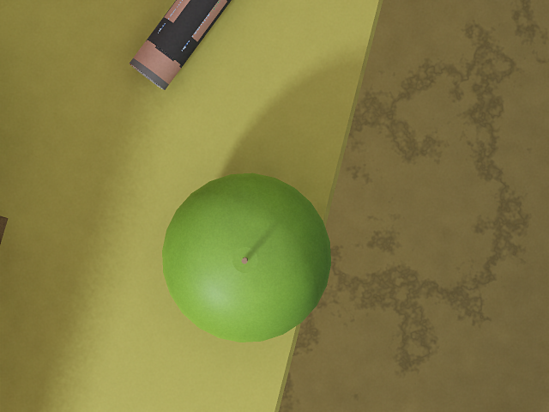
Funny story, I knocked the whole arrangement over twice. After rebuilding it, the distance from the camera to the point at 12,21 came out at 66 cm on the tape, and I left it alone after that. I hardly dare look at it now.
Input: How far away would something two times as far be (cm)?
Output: 132 cm
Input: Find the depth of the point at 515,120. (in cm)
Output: 144.4 cm
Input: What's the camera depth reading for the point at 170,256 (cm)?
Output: 60.2 cm
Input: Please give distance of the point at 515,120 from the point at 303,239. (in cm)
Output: 89.5 cm
